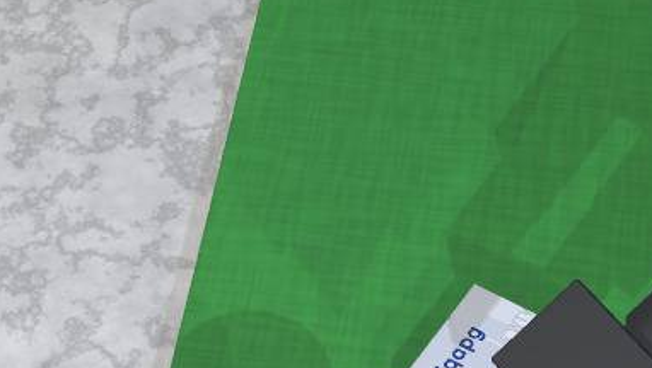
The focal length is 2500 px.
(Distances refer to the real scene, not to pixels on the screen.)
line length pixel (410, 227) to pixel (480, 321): 92 millimeters
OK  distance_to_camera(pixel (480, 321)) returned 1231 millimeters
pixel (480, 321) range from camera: 1231 millimeters
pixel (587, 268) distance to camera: 1284 millimeters
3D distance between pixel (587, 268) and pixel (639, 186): 62 millimeters
